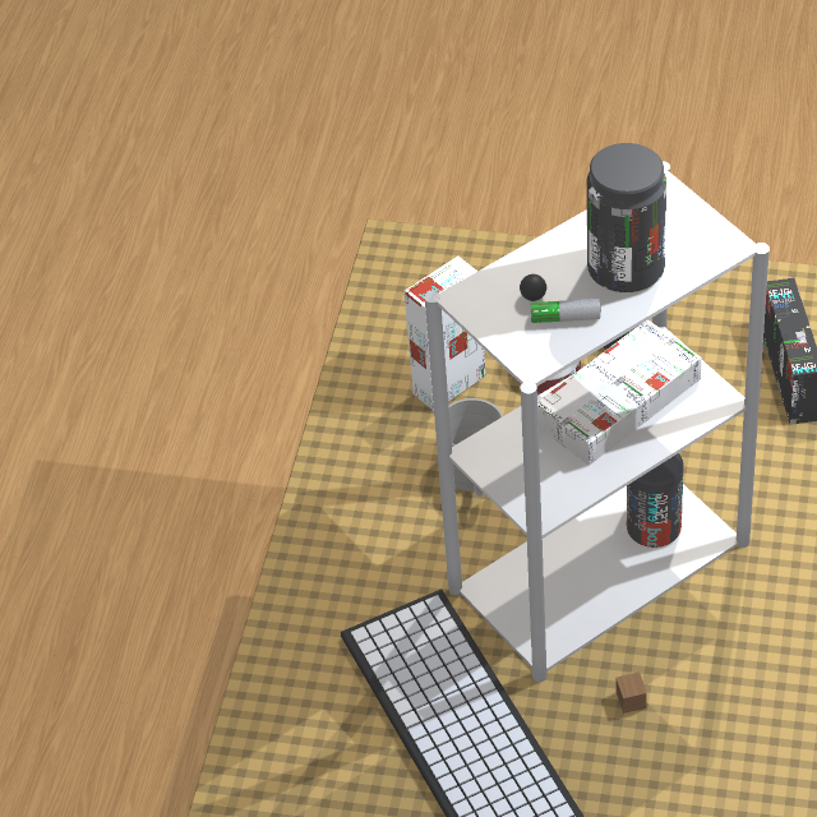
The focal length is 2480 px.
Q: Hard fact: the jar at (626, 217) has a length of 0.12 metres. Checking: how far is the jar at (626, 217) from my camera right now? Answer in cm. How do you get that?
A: Real span = 12.0 cm (as stated)
Opposite edges: (626, 143), (626, 291)
Span in the image = 291 - 143 = 148 px
Distance from the camera = focal length × real span / span in the image = 2480 × 12.0 / 148 = 201.1 cm
